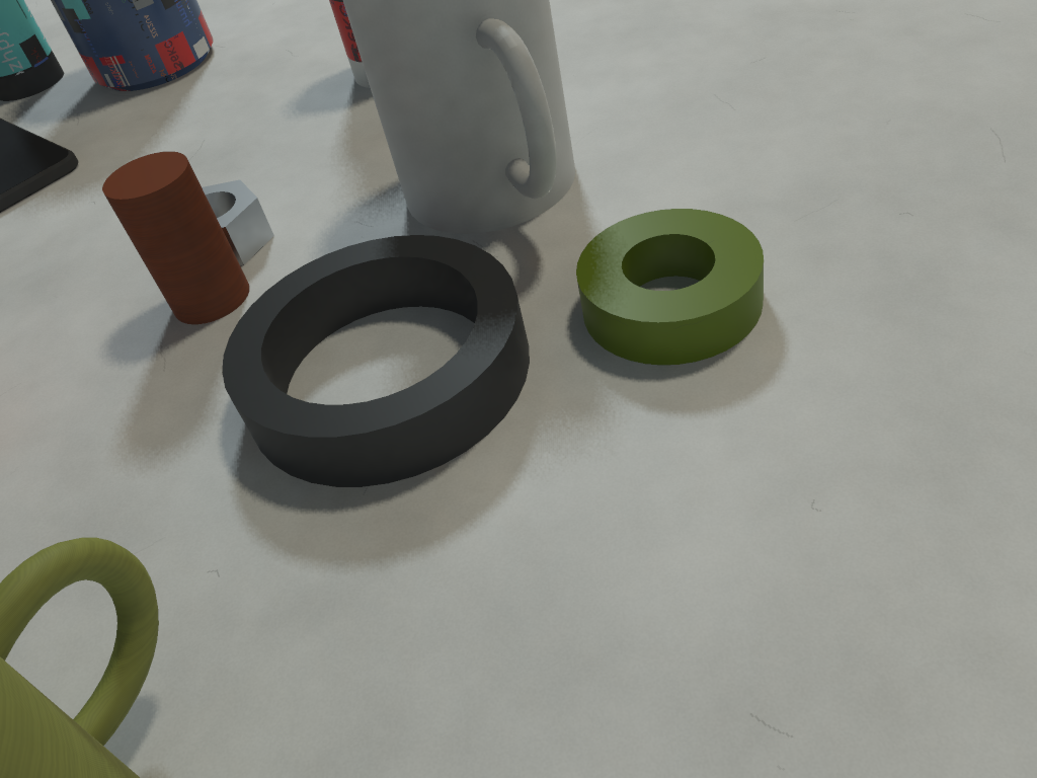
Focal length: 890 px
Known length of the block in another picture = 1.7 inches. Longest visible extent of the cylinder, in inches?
3
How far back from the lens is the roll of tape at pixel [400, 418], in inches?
11
